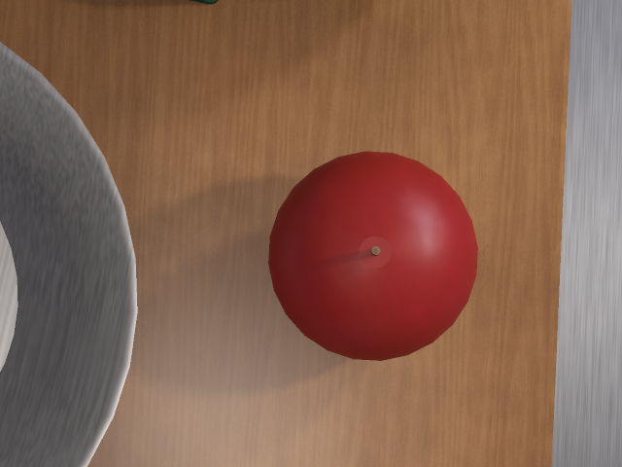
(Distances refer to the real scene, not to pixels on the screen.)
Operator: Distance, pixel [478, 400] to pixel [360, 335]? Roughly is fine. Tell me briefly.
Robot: About 7 centimetres.
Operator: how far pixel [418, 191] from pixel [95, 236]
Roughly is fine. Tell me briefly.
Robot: I'd say 11 centimetres.
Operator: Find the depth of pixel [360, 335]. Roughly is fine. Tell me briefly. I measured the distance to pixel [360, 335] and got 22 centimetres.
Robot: The camera is 22 centimetres from pixel [360, 335].
